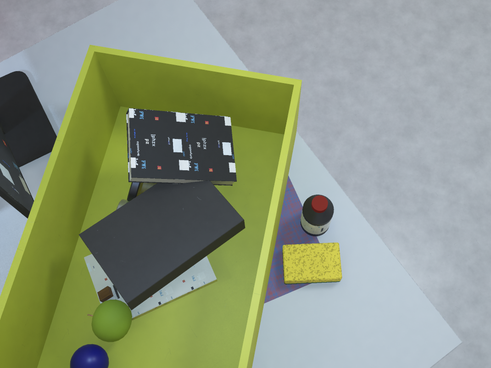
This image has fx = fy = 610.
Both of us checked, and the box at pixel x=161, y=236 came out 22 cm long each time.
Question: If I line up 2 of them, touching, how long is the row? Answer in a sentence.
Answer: That would be 44 cm.

